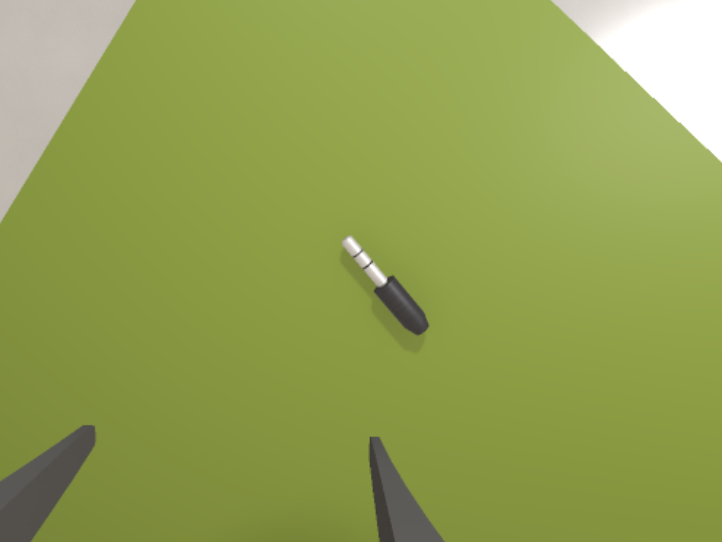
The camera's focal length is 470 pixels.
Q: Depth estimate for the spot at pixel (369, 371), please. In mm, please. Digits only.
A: 251
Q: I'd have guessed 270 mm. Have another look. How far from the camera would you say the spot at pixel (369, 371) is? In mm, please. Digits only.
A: 251
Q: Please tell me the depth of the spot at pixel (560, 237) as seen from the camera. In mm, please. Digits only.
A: 243
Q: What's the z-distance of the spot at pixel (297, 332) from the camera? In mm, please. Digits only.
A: 243
